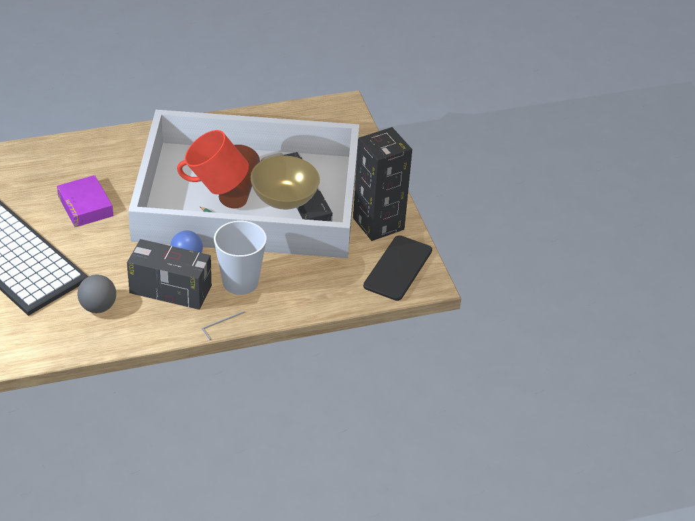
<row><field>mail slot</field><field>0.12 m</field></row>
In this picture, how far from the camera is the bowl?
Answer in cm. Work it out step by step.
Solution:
Actual size: about 12.6 cm
Edge pixels: (251, 182), (319, 182)
Size in pixels = 319 - 251 = 68 px
Focal length: about 1400 px
Distance = focal length * actual size / size in pixels = 1400 * 12.6 / 68 = 259.4 cm
